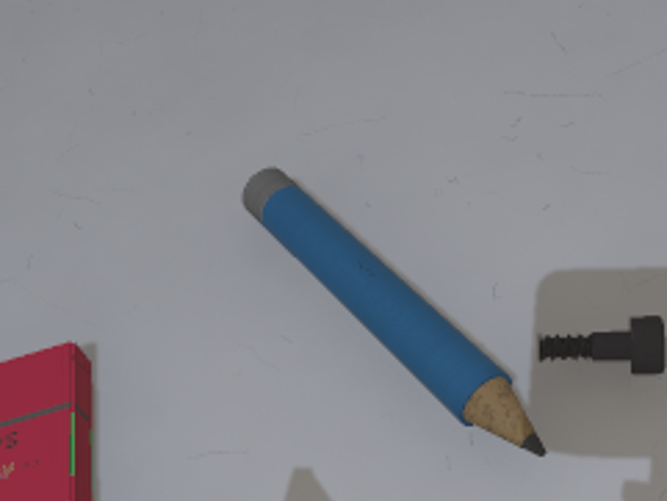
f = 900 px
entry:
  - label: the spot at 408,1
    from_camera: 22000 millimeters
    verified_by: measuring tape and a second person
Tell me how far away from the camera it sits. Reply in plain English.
It looks closer to 369 millimeters, so I'd double-check that 22000 millimeters.
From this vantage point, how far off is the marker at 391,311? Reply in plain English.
Maybe 246 millimeters.
